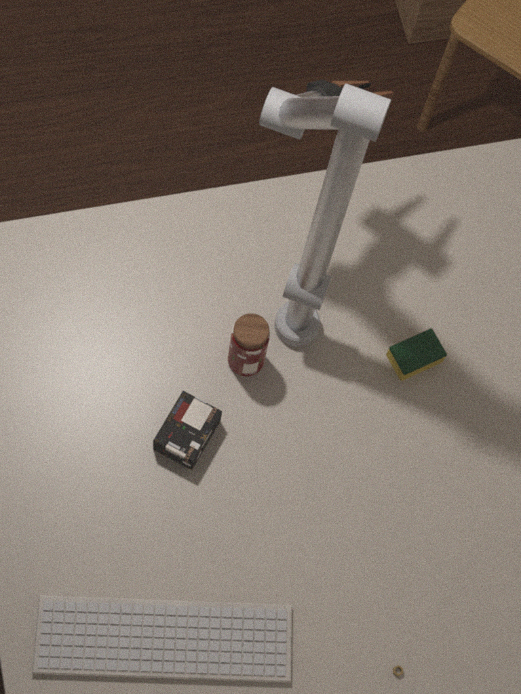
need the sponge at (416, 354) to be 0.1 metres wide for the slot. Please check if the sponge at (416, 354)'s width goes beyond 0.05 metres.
yes
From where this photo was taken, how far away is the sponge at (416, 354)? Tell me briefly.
Approximately 2.3 metres.
